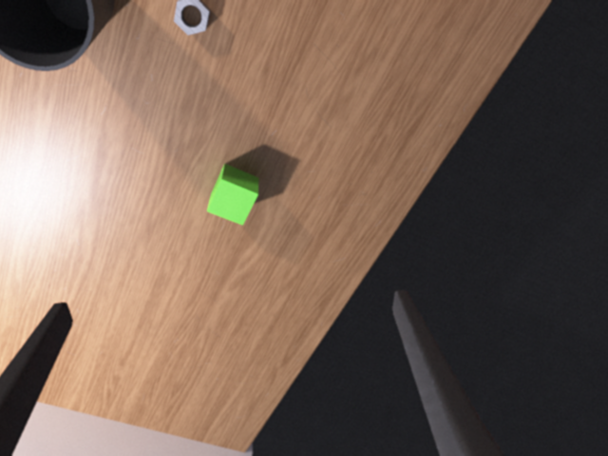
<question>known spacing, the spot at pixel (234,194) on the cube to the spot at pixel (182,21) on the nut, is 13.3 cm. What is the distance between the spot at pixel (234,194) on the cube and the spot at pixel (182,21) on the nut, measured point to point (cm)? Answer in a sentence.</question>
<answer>The vector from the spot at pixel (234,194) on the cube to the spot at pixel (182,21) on the nut has a length of 13.3 cm.</answer>
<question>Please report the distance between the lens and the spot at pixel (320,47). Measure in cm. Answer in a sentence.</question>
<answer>Along the camera's viewing axis, the spot at pixel (320,47) is 35.5 cm out.</answer>
